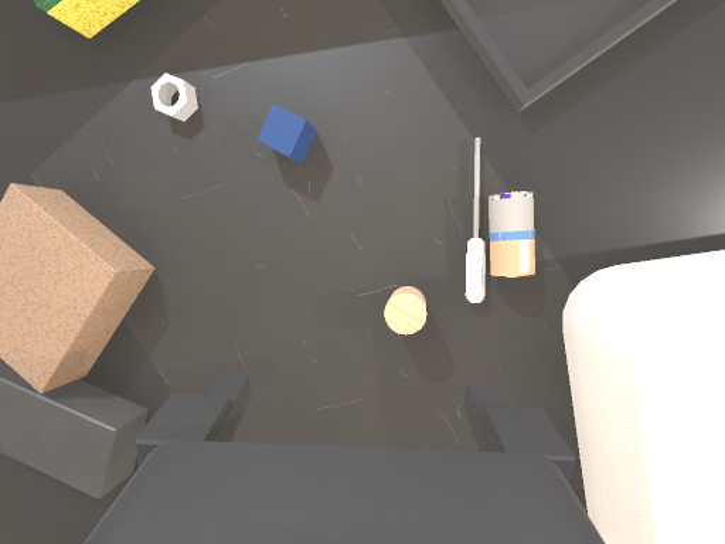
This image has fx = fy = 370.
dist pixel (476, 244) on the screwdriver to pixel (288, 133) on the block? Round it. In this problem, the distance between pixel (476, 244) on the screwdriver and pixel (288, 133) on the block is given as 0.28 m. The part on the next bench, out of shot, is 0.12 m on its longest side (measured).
0.28 m.
